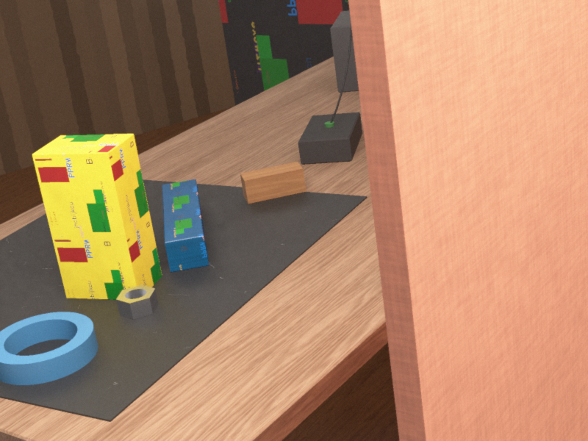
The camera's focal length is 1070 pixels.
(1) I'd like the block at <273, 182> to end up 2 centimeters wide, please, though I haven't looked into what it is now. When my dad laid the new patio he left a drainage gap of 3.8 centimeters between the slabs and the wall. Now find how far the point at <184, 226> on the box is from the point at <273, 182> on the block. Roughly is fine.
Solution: ~19 centimeters
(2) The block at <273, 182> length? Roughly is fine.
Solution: ~8 centimeters
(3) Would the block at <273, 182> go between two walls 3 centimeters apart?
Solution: no
